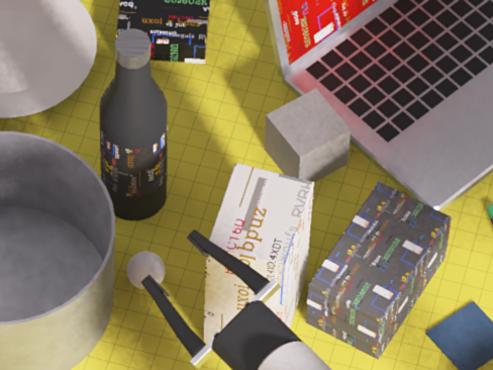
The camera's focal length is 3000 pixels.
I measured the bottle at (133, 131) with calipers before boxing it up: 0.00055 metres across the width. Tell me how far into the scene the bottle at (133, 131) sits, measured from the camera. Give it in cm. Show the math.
0.00055 metres can't be right, so I'll go by the picture.
Physical size ≈ 5.8 cm
Opposite edges: (100, 124), (167, 124)
Size in pixels = 167 − 100 = 67 px
Distance = focal length × physical size / size in pixels = 3000 × 5.8 / 67 = 259.7 cm
